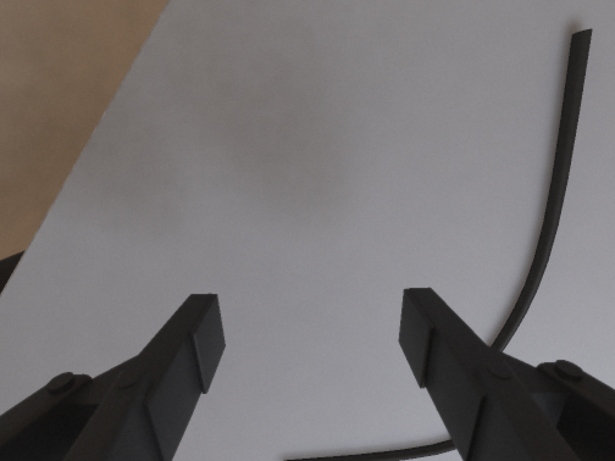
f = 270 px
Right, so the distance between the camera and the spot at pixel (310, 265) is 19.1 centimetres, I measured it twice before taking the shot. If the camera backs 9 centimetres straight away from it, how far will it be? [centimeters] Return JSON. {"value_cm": 28.1}
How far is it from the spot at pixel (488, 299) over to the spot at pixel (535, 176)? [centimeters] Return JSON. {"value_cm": 9.2}
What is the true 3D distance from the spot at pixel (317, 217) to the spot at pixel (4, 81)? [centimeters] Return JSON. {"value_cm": 68.4}
